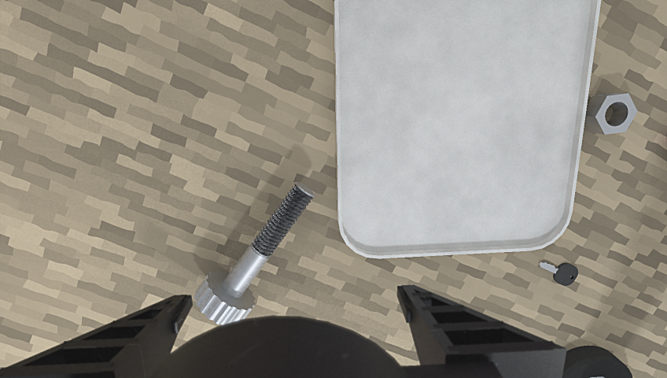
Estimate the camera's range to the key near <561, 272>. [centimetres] approx. 38.3 cm
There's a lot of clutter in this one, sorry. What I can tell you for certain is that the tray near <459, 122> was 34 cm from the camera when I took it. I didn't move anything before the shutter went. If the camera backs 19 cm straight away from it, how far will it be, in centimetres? 53 cm
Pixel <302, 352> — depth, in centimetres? approx. 6.6 cm
